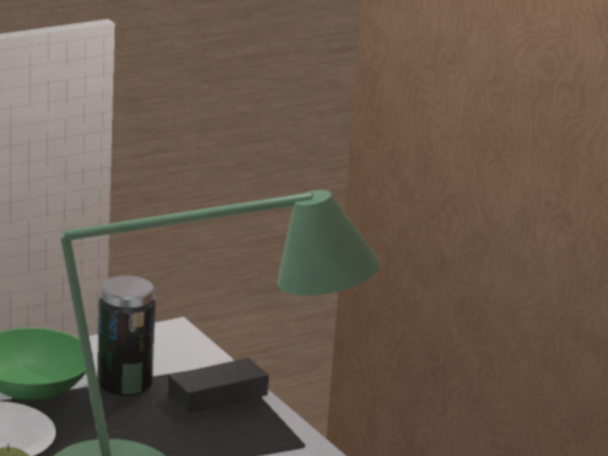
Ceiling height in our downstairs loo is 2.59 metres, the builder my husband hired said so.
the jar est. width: 0.07 metres
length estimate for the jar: 0.15 metres
